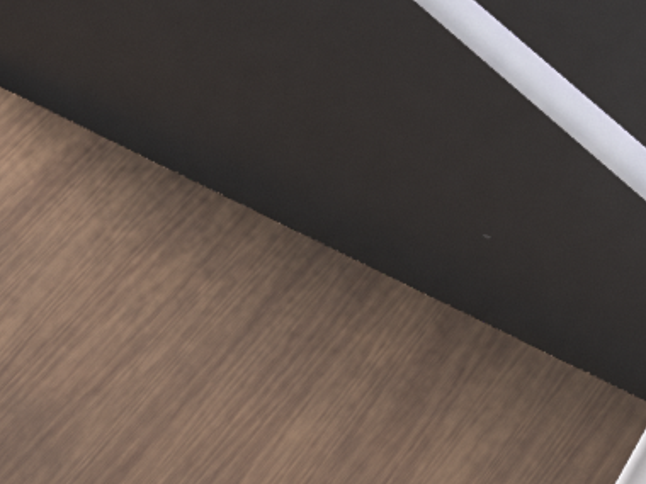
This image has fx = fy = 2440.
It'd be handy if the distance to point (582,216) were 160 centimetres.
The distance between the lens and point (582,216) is 104.2 centimetres.
